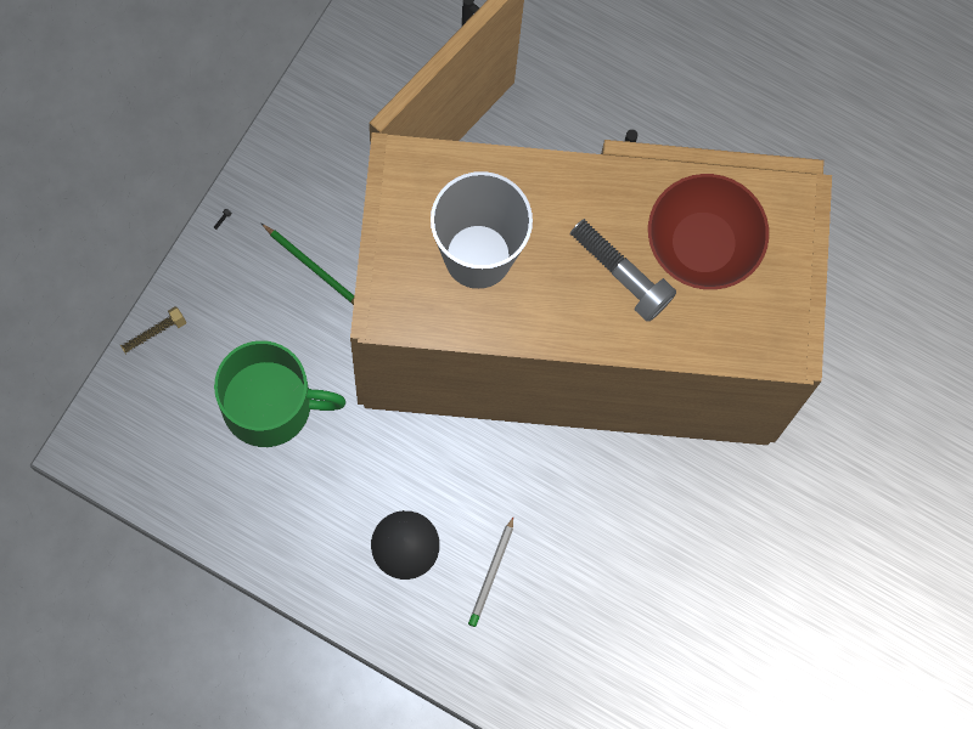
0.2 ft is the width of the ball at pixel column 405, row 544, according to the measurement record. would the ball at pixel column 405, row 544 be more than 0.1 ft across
Yes
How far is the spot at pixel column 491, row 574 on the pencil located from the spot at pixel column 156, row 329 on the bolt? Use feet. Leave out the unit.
1.3
